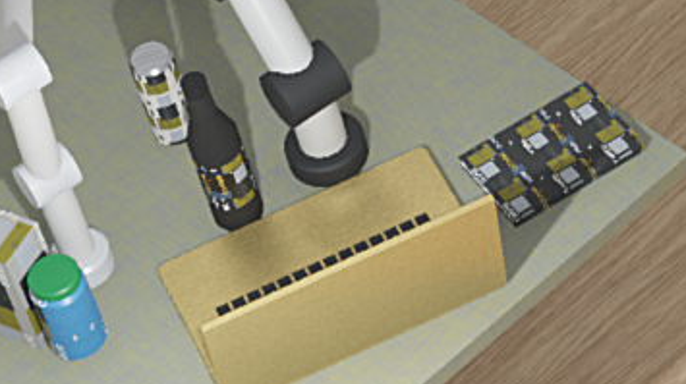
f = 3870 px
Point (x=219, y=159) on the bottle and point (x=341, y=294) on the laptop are 0.28 metres apart.
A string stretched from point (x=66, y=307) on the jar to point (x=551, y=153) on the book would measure 0.58 metres.
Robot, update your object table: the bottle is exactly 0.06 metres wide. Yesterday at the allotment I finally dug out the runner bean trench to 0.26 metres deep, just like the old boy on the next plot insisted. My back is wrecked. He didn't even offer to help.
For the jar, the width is 0.06 metres.
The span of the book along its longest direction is 0.18 metres.
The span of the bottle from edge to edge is 0.06 metres.
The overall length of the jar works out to 0.13 metres.
